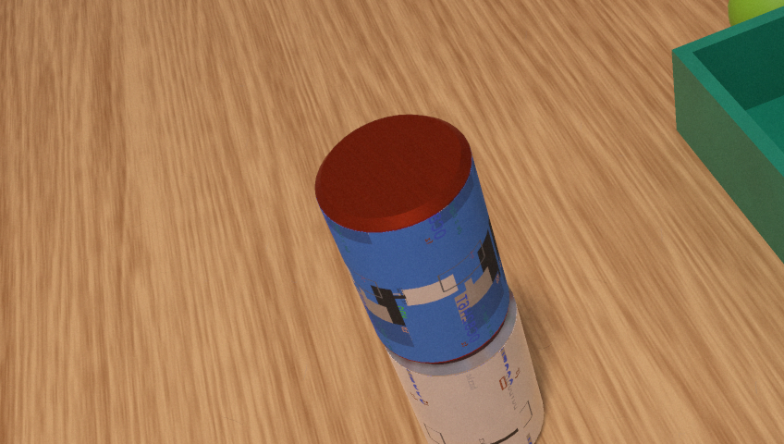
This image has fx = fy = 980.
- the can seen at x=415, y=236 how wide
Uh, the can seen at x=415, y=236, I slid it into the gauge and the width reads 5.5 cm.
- 5.5 cm
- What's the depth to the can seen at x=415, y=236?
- 32.9 cm
